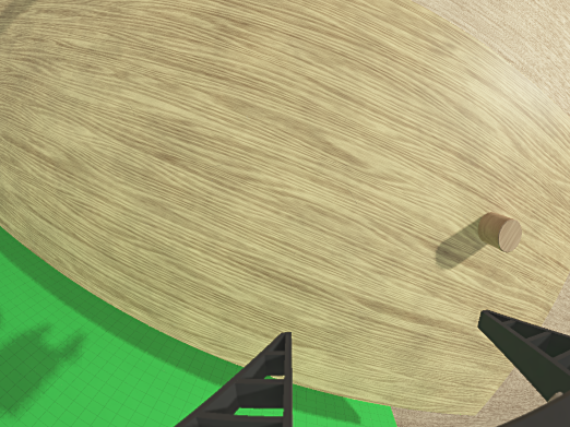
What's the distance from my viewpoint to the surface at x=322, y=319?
33 cm.
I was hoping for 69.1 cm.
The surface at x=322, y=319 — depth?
33 cm.
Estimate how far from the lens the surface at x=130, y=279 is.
33.4 cm.
